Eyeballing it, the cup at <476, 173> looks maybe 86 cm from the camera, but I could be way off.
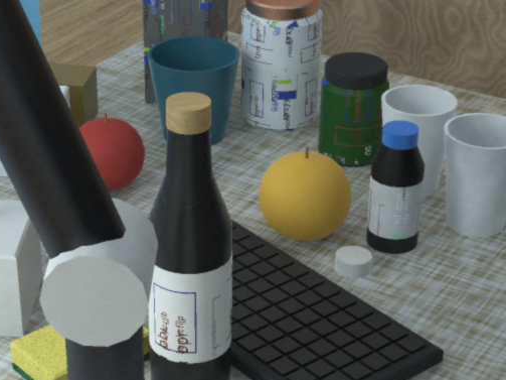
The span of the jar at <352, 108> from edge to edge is 6 cm.
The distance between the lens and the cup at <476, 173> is 113 cm.
